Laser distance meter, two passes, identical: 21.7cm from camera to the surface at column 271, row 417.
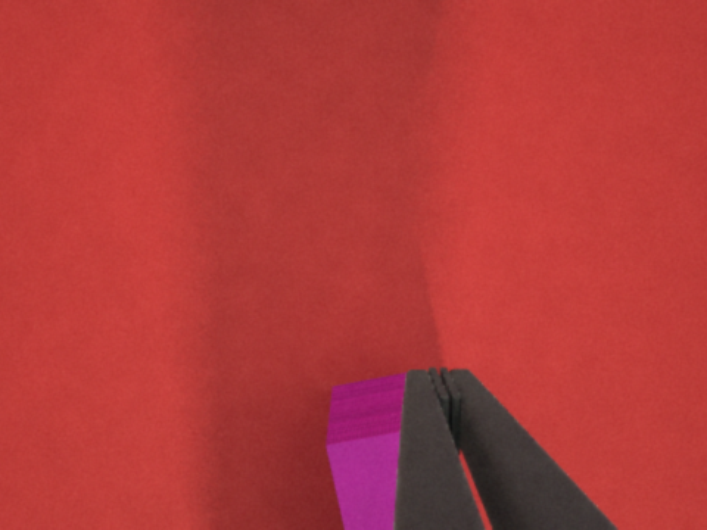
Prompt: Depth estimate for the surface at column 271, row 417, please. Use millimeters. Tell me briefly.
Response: Using the given value, 217 mm.

